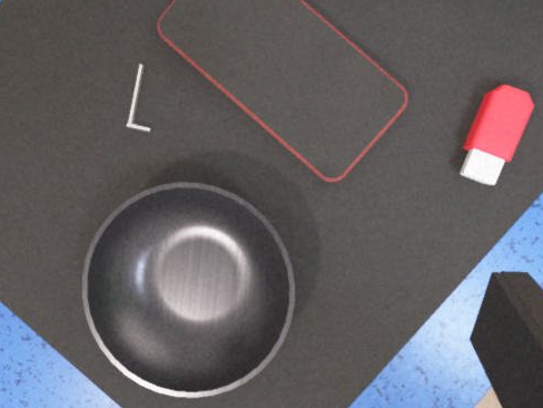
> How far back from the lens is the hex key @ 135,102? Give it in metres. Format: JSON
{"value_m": 0.277}
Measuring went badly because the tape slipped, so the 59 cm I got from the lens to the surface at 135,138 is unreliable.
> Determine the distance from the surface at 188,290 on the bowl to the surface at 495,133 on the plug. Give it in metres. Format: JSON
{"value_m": 0.21}
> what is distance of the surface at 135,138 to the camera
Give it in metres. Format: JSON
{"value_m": 0.281}
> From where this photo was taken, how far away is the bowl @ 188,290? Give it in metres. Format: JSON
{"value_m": 0.279}
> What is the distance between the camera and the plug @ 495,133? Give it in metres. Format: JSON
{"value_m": 0.248}
